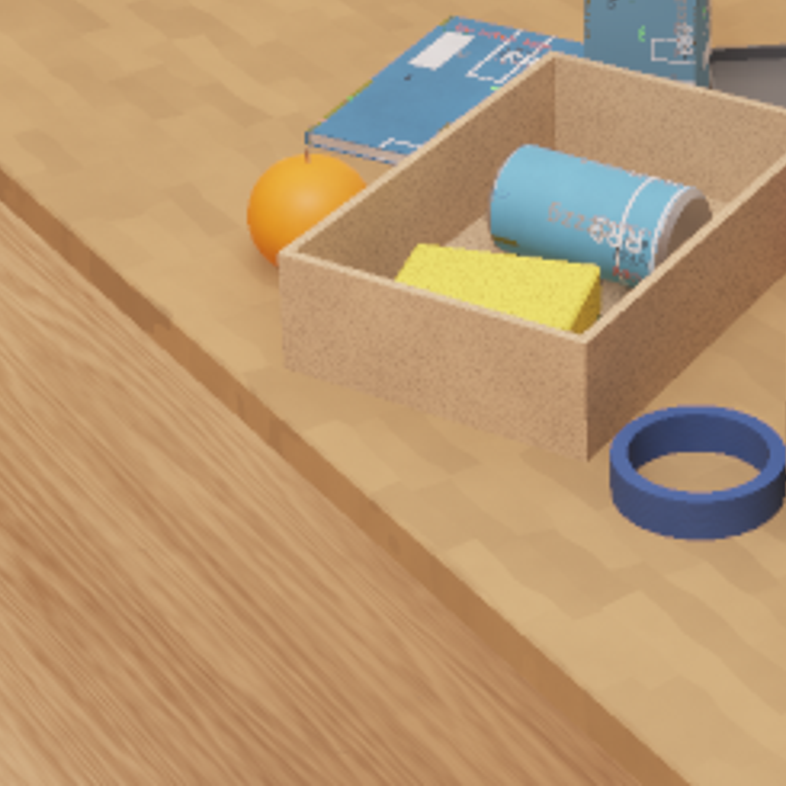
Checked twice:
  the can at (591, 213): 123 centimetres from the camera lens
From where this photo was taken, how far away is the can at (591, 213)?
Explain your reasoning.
Distance from the camera = 123.0 cm (your figure)
There's nothing to calculate: the depth is 123.0 cm.
